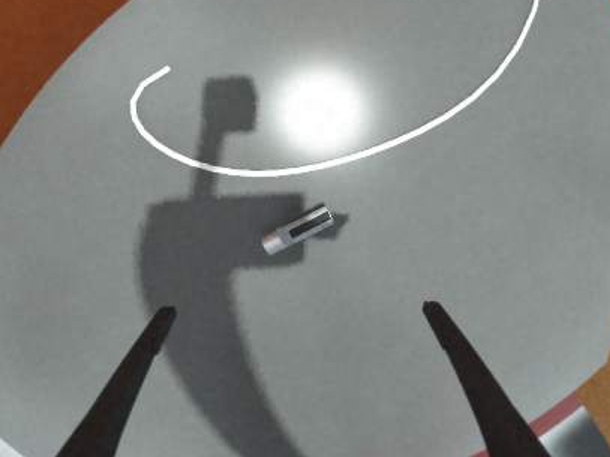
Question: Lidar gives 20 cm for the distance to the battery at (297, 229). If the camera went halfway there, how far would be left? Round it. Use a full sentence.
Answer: That comes to 10 cm.

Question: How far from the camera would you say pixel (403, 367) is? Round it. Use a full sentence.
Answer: The range from the camera to pixel (403, 367) is 28 cm.

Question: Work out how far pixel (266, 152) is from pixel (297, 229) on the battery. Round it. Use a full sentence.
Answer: A straight line from pixel (297, 229) on the battery to pixel (266, 152) would be 6 cm long.

